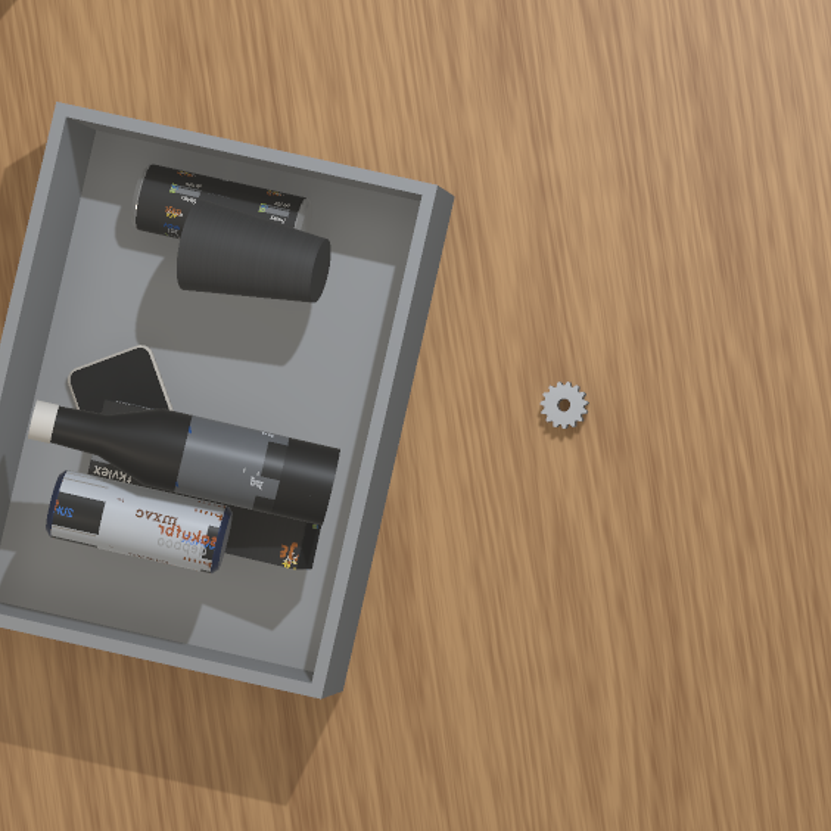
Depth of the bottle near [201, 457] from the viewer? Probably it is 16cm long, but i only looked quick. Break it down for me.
Actual size ~ 23.0 cm
Endpoints: (33, 419), (332, 487)
Apparent size = sqrt((332 - 33)**2 + (487 - 419)**2) = 307 px
Focal length ~ 4050 px
Depth = focal length * actual size / apparent size = 4050 * 23.0 / 307 = 303.4 cm
